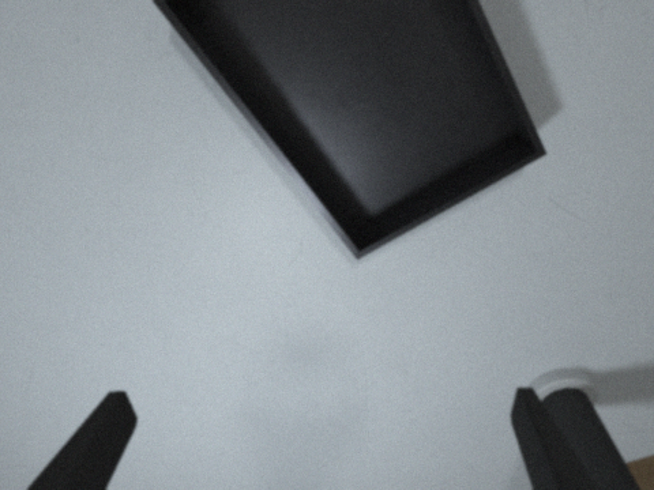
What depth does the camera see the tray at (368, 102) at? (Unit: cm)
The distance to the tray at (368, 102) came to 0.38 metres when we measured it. 38 cm.
